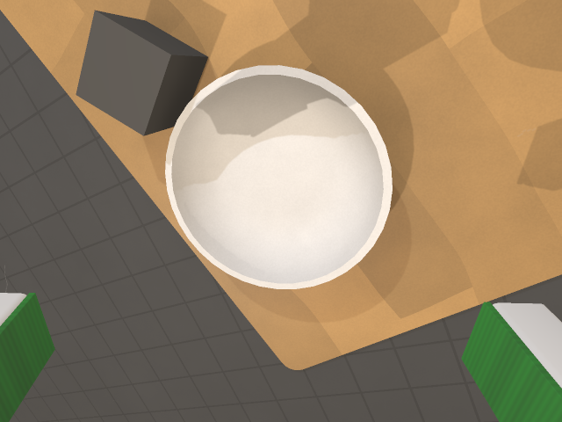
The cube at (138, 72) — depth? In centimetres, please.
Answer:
12.4 cm
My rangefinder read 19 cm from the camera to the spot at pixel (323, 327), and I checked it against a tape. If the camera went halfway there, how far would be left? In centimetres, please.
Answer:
9.5 cm
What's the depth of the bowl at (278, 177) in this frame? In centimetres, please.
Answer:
16.1 cm
